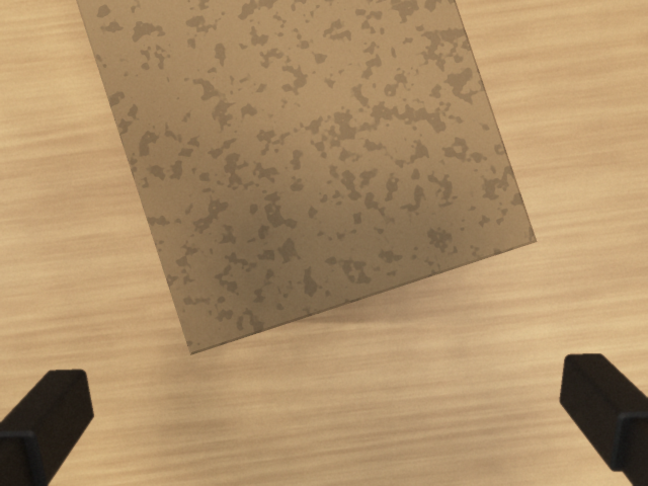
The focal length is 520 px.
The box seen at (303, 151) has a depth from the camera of 14.4 cm.
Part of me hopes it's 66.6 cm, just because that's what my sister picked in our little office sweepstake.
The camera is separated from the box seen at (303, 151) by 14.4 cm.
